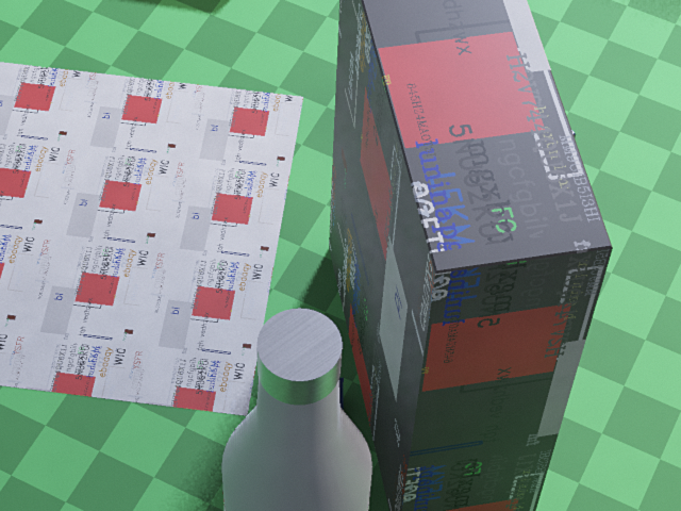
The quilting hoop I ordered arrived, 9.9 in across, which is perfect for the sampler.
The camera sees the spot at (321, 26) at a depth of 38.4 in.
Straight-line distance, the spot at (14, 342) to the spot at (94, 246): 2.8 in.
